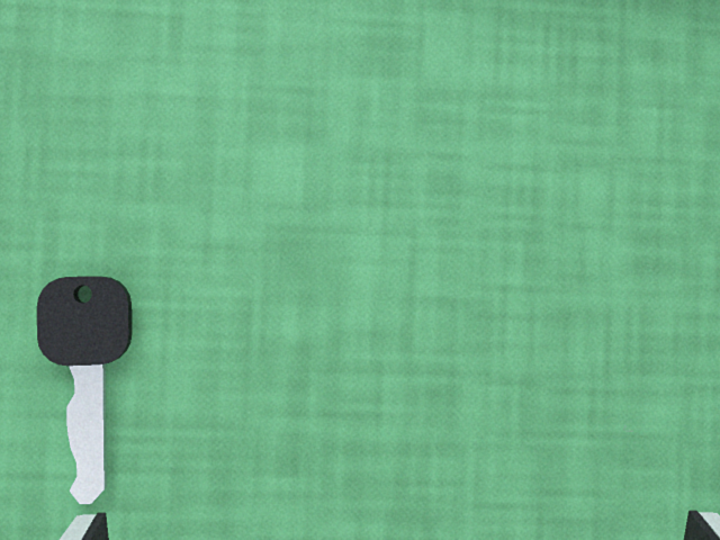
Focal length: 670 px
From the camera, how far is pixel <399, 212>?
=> The camera is 15.9 cm from pixel <399, 212>.
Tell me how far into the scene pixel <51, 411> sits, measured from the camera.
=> Maybe 15.2 cm.
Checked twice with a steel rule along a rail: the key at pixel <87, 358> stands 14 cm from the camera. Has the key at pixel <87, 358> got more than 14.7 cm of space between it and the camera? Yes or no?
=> No.
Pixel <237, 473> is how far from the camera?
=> It's 14.4 cm away.
